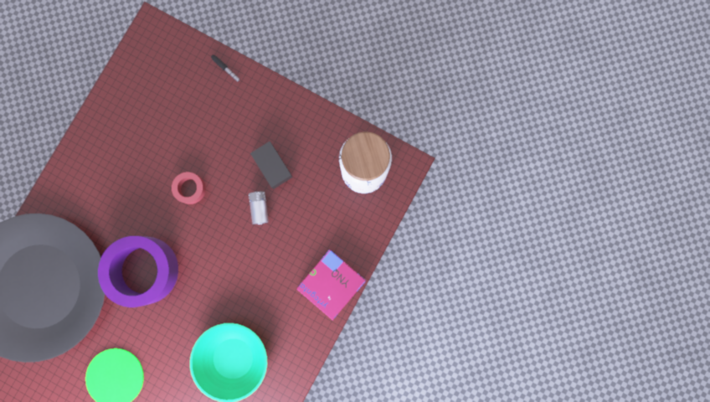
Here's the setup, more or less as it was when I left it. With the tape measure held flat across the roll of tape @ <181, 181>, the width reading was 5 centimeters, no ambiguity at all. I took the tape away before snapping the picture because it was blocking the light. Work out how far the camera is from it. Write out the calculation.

True span = 5.0 cm (as stated)
Edge pixels: (173, 180), (203, 195)
Apparent span = √((203 − 173)² + (195 − 180)²) = 34 px
Focal length ≈ 560 px
Depth = focal length × true span / apparent span = 560 × 5.0 / 34 = 82.4 cm
